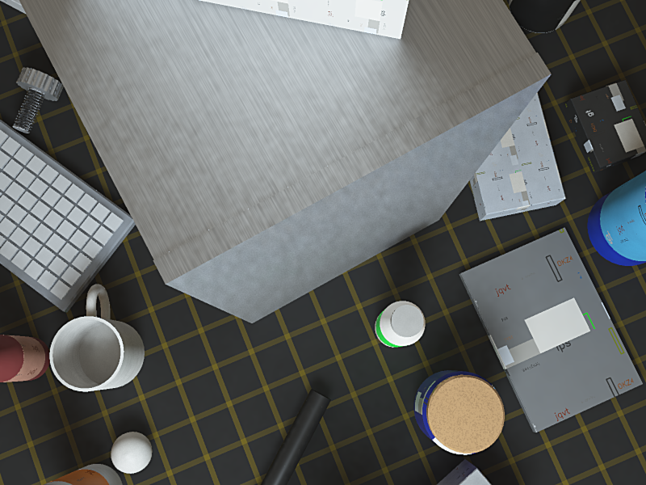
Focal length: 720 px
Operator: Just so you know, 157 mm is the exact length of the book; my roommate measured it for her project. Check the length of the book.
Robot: 157 mm
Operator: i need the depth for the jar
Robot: 581 mm
